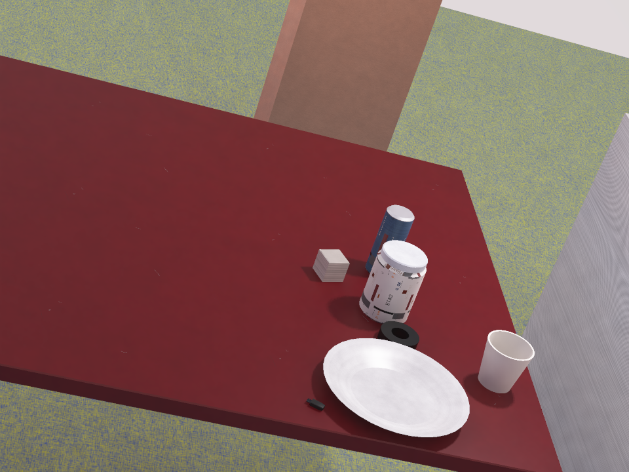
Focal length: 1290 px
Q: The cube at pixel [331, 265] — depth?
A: 2.3 metres
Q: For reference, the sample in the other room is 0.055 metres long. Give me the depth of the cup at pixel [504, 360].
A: 2.13 metres
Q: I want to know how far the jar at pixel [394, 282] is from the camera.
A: 2.2 metres
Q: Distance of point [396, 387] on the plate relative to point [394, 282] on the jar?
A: 0.2 metres
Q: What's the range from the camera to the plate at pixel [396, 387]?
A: 2.09 metres
